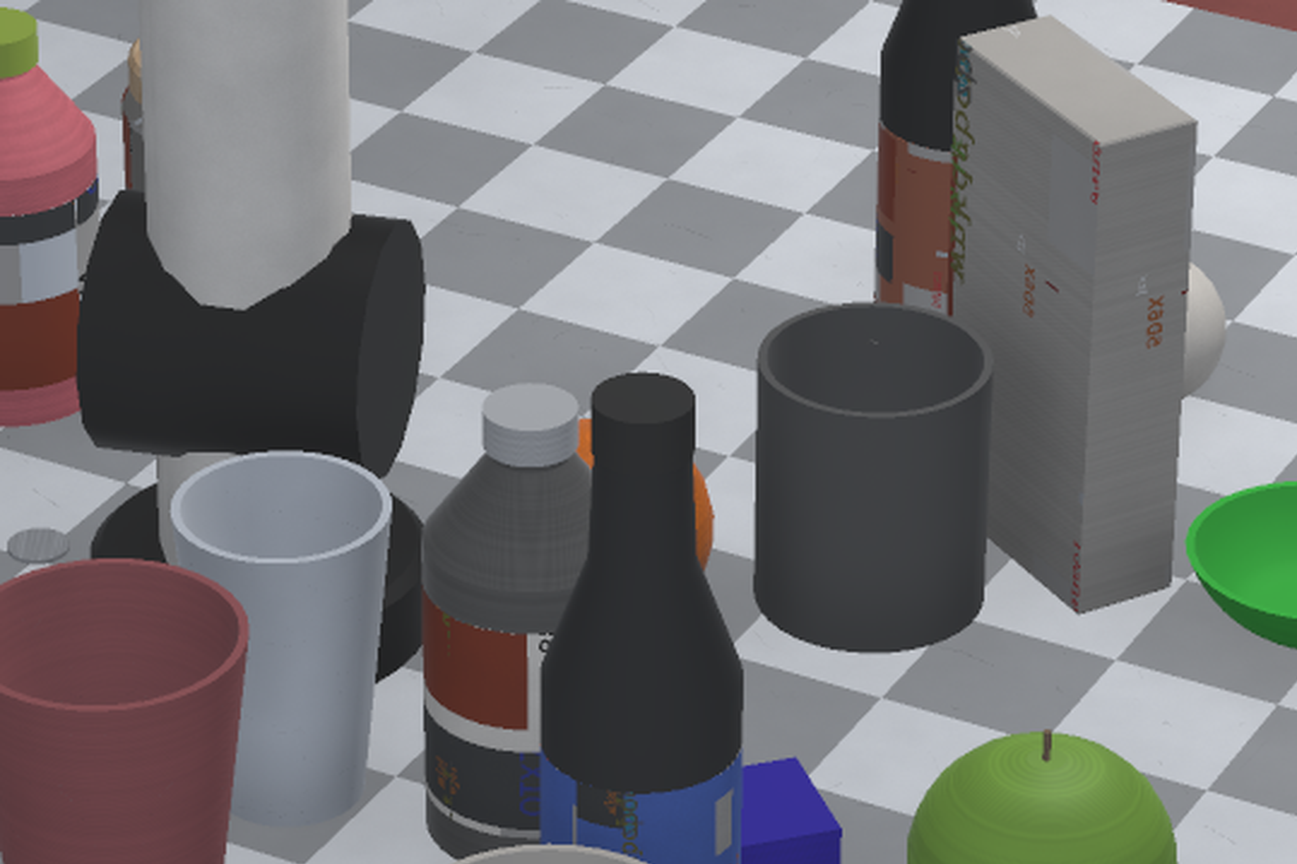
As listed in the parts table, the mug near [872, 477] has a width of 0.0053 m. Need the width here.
It looks closer to 0.08 m, so I'd double-check that 0.0053 m.

